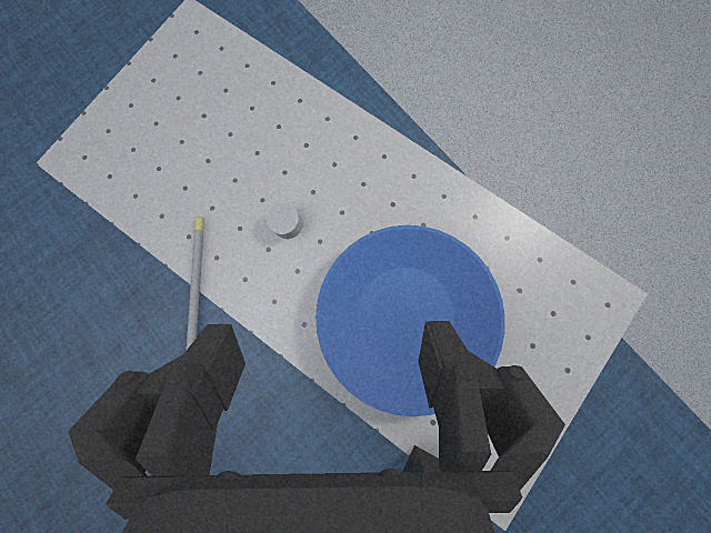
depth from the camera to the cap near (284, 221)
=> About 22.6 centimeters from the camera.
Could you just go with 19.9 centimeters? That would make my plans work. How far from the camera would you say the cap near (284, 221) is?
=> That's 22.6 centimeters.
